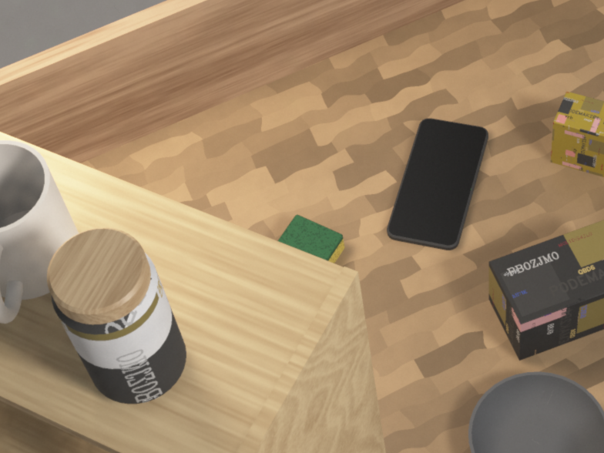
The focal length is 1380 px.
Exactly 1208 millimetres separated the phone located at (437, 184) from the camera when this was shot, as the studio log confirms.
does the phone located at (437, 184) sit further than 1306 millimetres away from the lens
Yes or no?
no

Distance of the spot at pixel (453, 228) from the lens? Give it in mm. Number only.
1182

